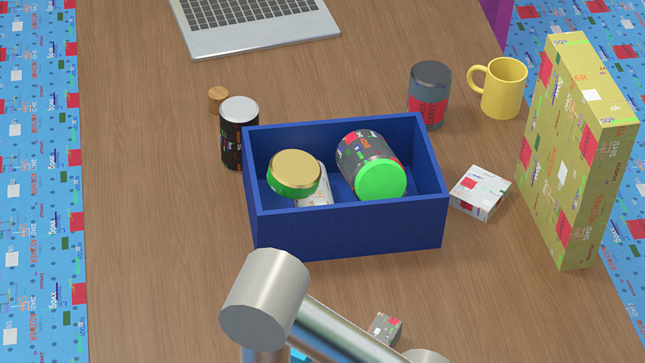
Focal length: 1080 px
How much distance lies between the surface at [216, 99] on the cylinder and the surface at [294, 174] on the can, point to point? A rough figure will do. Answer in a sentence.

The straight-line distance between the surface at [216, 99] on the cylinder and the surface at [294, 174] on the can is 1 foot.

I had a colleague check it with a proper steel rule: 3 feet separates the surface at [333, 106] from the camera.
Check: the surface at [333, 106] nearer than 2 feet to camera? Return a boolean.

False

